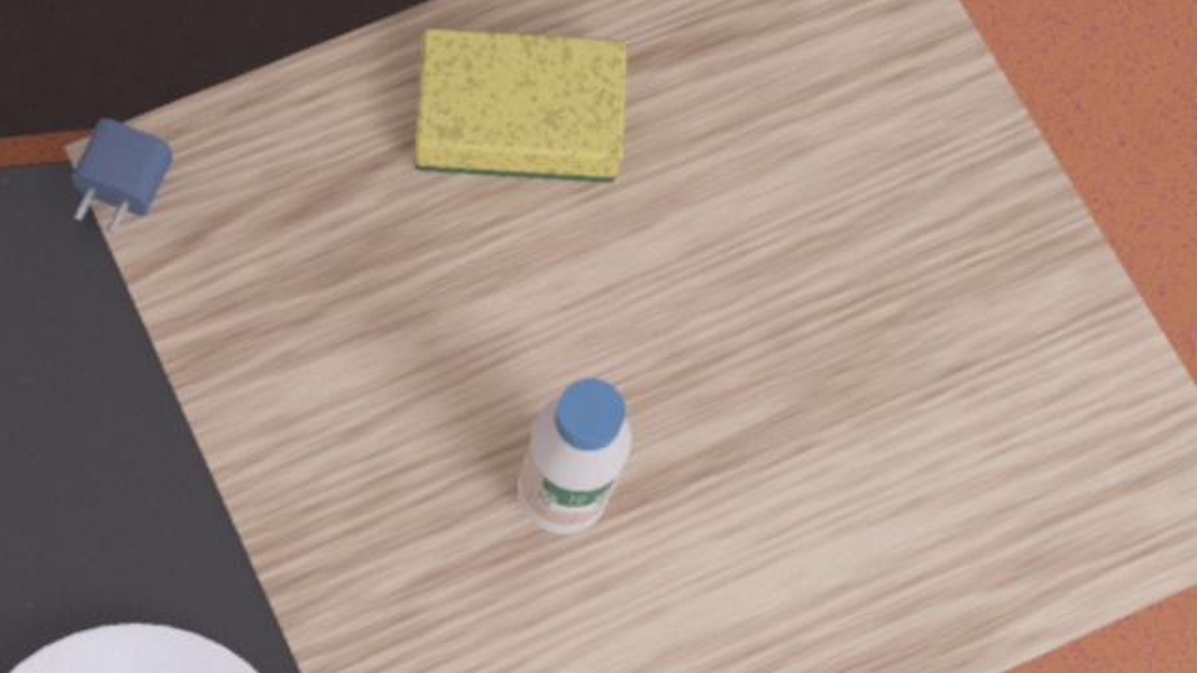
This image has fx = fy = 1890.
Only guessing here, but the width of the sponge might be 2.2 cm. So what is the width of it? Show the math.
Depth ≈ 96.4 cm
Endpoints: (420, 99), (623, 112)
Size in the image = sqrt((623 - 420)^2 + (112 - 99)^2) = 203 px
Physical size = depth * size in the image / focal length = 96.4 * 203 / 1890 = 10.4 cm
